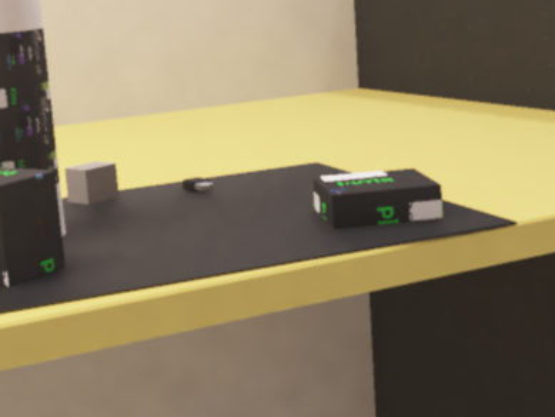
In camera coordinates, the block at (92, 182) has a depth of 97.6 centimeters.
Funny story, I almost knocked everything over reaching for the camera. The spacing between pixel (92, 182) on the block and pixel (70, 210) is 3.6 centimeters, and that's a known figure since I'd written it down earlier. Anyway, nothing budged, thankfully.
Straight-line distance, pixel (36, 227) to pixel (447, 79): 90.8 centimeters.
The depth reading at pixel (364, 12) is 170.6 centimeters.
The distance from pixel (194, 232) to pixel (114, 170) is 18 centimeters.
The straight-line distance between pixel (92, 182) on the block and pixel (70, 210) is 3.6 centimeters.
